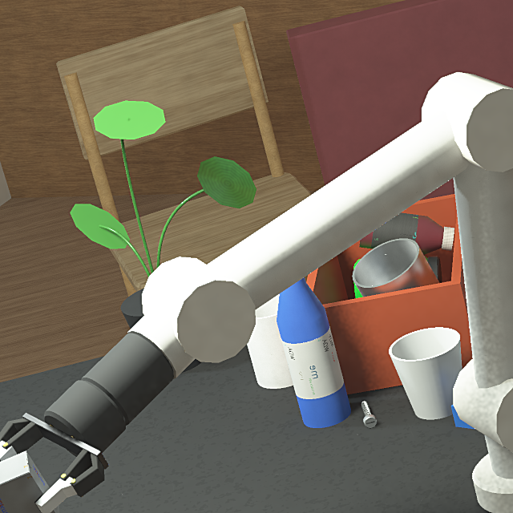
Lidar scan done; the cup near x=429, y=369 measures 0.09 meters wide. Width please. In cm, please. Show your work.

Real span ≈ 9.0 cm (given)
So the width is 9.0 cm.
